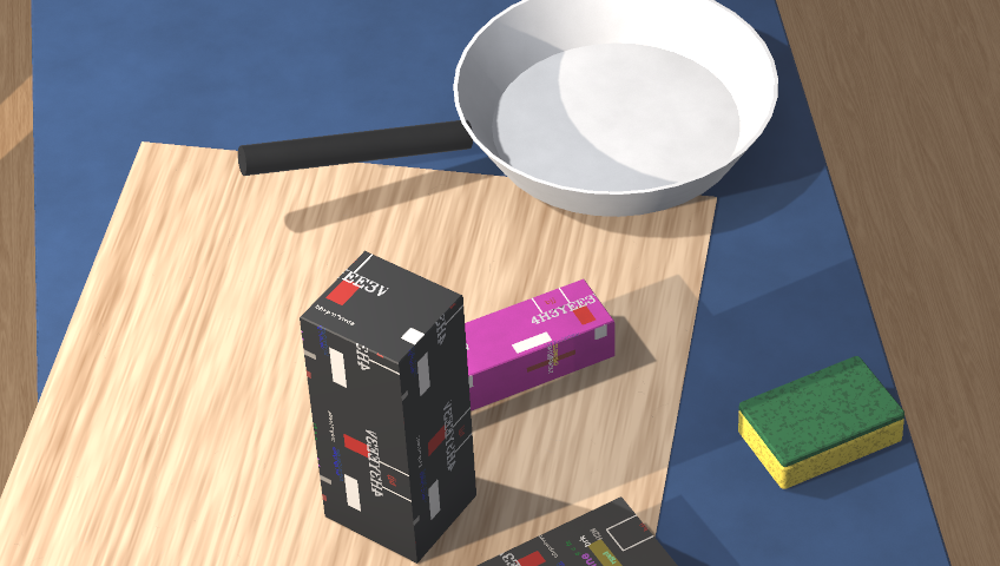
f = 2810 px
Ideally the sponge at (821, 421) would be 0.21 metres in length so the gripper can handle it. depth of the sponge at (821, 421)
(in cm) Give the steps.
True span ≈ 9.9 cm
Opposite edges: (752, 449), (888, 393)
Apparent span = √((888 - 752)² + (449 - 393)²) = 147 px
Depth = focal length × true span / apparent span = 2810 × 9.9 / 147 = 189.2 cm
